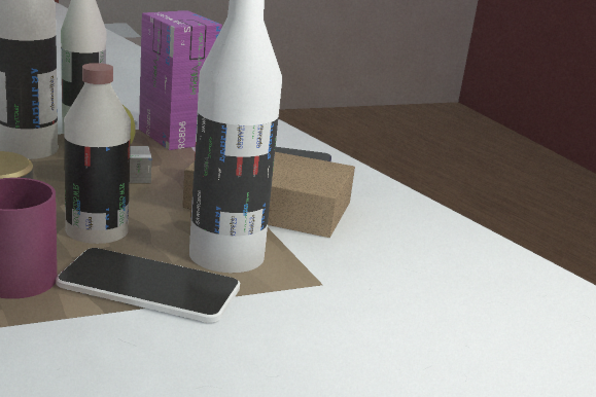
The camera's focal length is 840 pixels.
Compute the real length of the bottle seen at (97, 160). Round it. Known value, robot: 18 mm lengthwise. It looks closer to 18 centimetres, so I'd double-check that 18 mm.
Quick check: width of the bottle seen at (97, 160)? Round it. Just about 6 centimetres.
